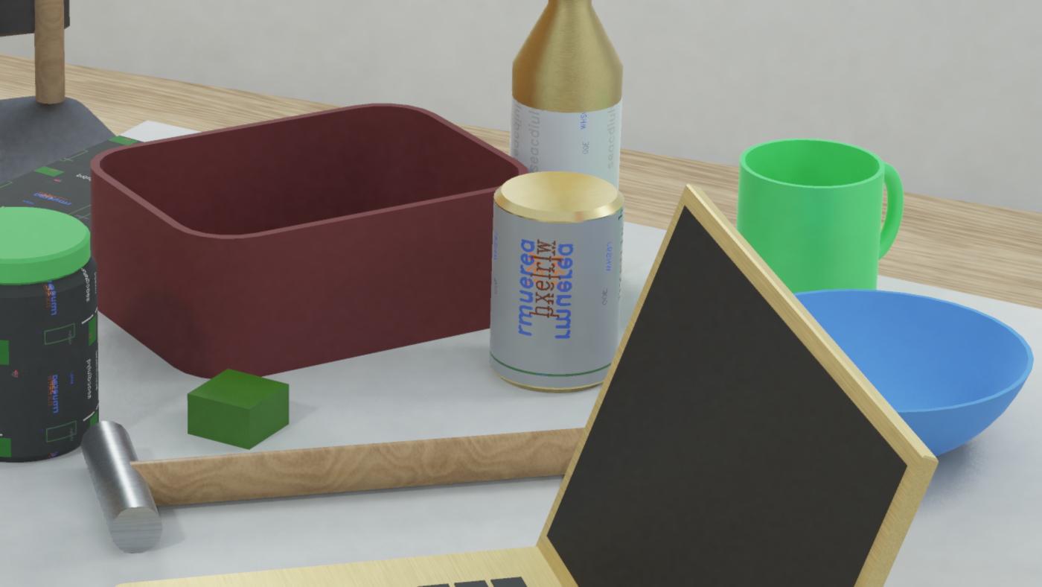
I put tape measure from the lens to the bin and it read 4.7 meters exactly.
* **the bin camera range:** 4.7 meters
